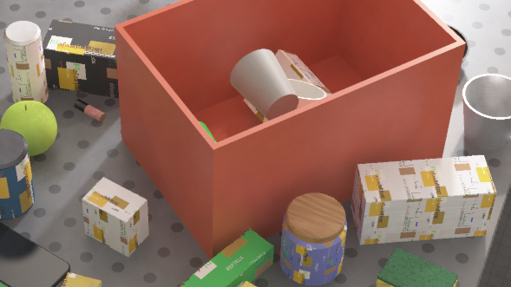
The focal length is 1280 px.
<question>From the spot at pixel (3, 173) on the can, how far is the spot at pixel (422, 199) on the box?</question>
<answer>0.55 m</answer>
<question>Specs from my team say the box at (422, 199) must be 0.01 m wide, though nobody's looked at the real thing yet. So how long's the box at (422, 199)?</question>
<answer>0.19 m</answer>
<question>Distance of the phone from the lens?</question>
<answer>1.7 m</answer>
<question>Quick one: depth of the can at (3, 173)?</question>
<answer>1.69 m</answer>
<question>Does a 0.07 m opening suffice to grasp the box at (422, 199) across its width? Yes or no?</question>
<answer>No</answer>
